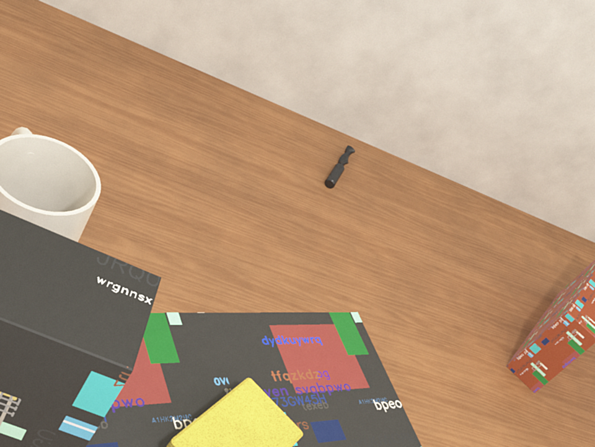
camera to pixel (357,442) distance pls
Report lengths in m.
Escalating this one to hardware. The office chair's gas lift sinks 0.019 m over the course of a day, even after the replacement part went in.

0.625

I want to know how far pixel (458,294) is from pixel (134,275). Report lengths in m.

0.498

